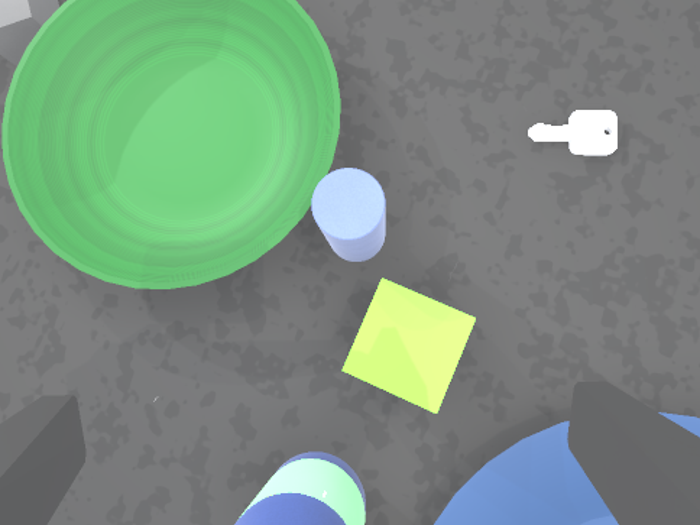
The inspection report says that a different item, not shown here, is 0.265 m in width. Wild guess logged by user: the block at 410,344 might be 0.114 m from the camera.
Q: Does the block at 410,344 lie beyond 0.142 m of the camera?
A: Yes.
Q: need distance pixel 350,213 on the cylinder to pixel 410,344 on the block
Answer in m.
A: 0.059 m.
